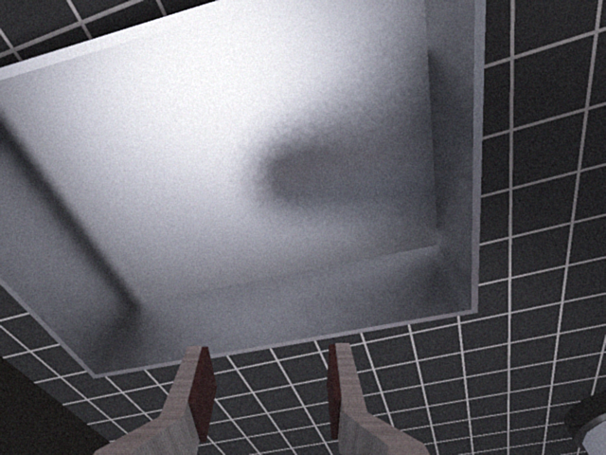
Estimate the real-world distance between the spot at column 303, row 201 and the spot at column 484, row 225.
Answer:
The segment joining the spot at column 303, row 201 and the spot at column 484, row 225 has a length of 0.113 m.
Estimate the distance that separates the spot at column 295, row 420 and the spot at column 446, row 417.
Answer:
A string stretched from the spot at column 295, row 420 to the spot at column 446, row 417 would measure 0.145 m.
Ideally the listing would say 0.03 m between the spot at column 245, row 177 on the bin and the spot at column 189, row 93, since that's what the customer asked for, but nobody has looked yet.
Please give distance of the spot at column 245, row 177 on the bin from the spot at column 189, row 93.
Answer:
The distance from the spot at column 245, row 177 on the bin to the spot at column 189, row 93 is 0.05 m.
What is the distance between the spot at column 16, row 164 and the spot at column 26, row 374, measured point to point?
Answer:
Going straight from the spot at column 16, row 164 to the spot at column 26, row 374 covers 0.212 m.
